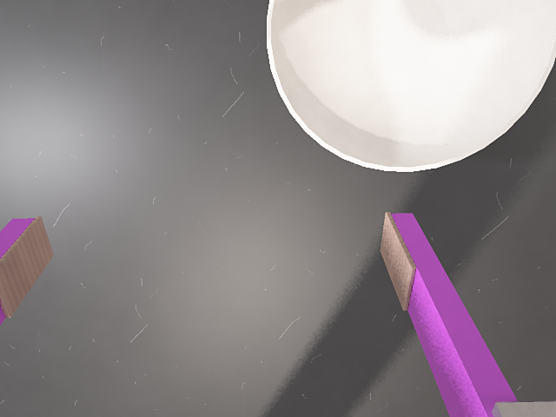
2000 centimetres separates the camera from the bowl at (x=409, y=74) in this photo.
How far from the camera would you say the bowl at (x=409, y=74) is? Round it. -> That 2000 centimetres doesn't fit this picture. I'd estimate 33 centimetres.
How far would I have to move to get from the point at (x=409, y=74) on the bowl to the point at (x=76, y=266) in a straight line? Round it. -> approximately 34 centimetres
